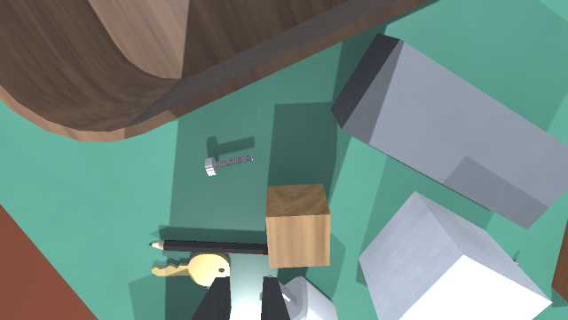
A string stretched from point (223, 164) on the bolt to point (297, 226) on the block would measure 2 inches.
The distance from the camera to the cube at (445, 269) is 6 inches.
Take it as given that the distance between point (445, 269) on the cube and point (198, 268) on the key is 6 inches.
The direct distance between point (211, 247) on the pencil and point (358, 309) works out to 5 inches.
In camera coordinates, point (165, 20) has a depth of 7 inches.
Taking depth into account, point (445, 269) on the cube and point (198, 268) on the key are 6 inches apart.
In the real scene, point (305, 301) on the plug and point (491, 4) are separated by 8 inches, point to point.
